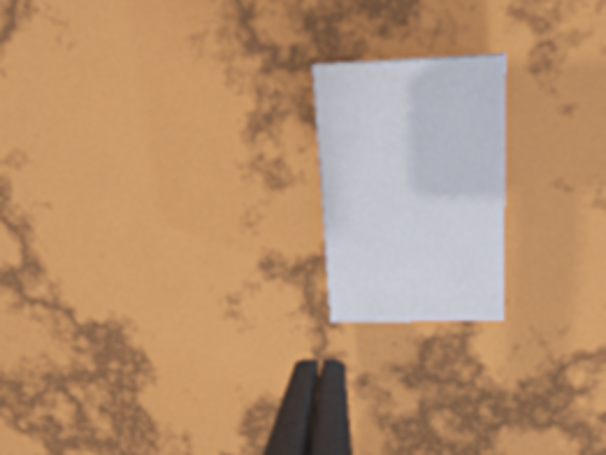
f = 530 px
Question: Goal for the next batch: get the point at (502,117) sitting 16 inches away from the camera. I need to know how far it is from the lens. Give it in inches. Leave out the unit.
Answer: 4.7

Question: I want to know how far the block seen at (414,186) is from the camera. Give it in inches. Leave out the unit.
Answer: 5

